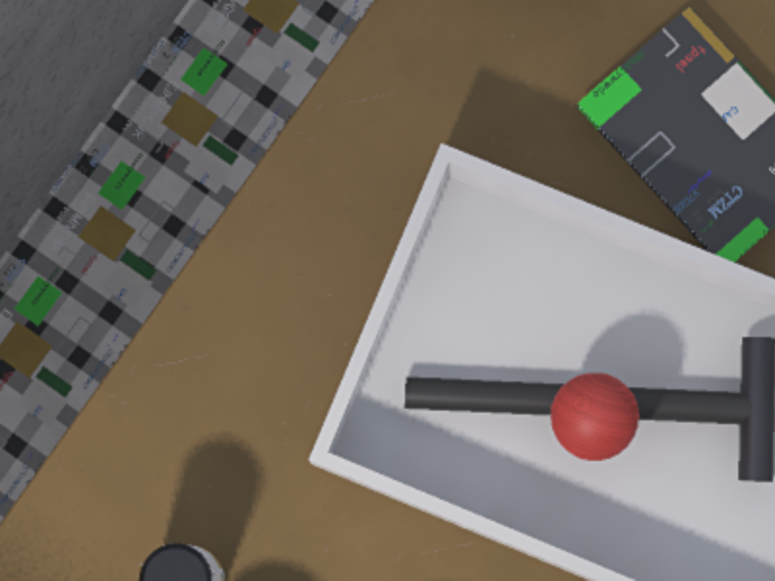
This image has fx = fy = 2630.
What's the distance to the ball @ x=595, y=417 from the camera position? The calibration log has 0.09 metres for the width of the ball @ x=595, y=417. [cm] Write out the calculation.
Actual size = 9.0 cm (as stated)
Edges: (551, 416), (638, 416)
Size in pixels = 638 - 551 = 87 px
Distance from the camera = focal length · actual size / size in pixels = 2630 · 9.0 / 87 = 272.1 cm
